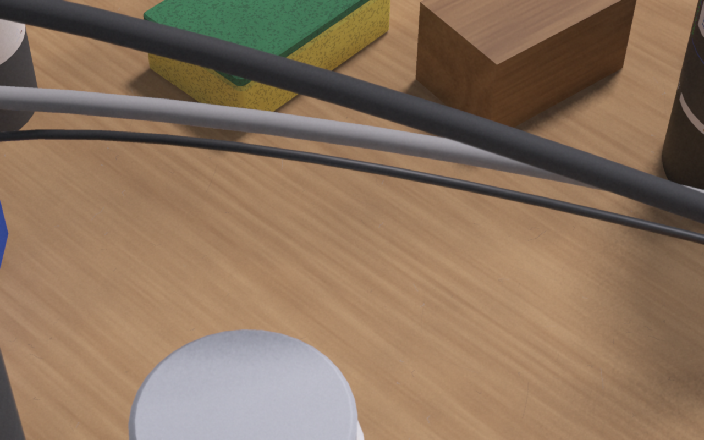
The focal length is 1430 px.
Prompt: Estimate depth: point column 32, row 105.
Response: 43.4 centimetres

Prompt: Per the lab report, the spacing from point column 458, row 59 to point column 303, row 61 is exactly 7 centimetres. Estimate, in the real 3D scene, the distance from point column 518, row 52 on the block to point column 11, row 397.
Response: 34.3 centimetres

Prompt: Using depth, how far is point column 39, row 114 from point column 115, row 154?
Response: 4.5 centimetres

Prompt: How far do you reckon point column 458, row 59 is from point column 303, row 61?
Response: 7 centimetres

